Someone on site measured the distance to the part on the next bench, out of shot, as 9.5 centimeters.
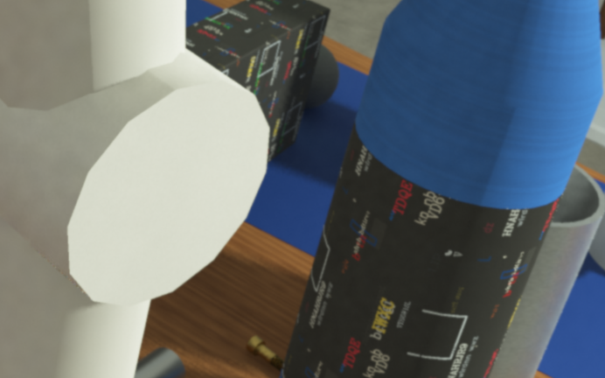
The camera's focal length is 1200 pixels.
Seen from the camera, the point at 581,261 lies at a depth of 50.4 centimeters.
